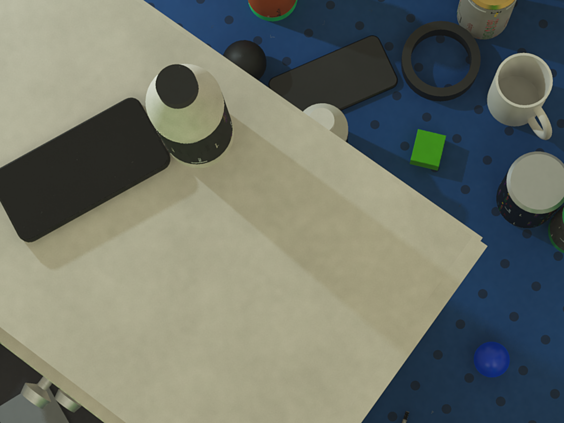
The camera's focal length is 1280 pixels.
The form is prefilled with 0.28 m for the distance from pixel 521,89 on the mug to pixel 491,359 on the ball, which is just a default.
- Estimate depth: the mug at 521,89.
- 1.614 m
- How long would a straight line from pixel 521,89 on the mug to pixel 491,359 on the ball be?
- 0.349 m
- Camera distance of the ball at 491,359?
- 1.517 m
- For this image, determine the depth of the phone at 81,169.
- 1.061 m
